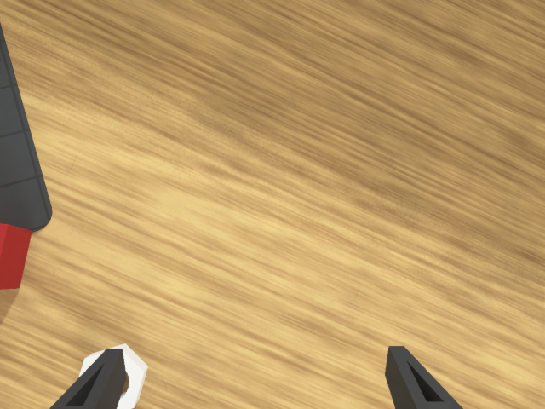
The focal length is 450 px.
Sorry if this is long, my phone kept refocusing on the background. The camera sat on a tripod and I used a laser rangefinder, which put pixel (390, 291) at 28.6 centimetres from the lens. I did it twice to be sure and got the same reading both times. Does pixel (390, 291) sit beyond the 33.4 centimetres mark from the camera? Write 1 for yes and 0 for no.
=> 0
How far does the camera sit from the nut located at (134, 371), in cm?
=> 24.3
